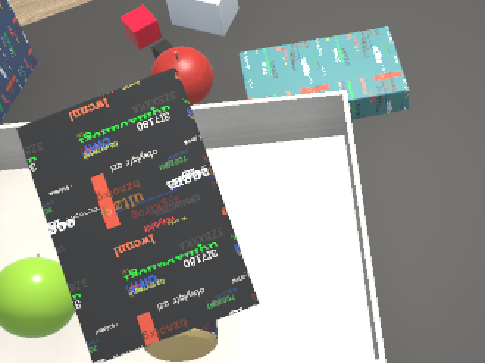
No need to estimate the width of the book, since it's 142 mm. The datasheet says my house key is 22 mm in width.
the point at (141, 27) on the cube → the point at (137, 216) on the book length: 308 mm
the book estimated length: 204 mm
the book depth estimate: 744 mm
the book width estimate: 142 mm
